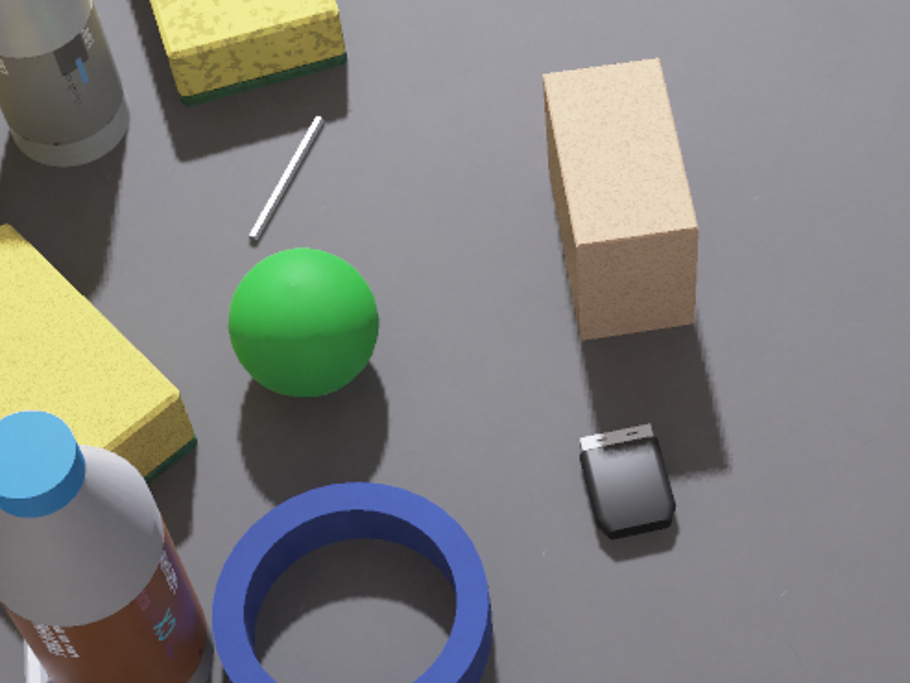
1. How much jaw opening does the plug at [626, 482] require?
30 millimeters
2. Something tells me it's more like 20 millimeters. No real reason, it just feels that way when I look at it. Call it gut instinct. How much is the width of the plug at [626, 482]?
30 millimeters
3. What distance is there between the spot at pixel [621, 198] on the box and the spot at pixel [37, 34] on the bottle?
232 millimeters
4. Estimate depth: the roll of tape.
783 millimeters
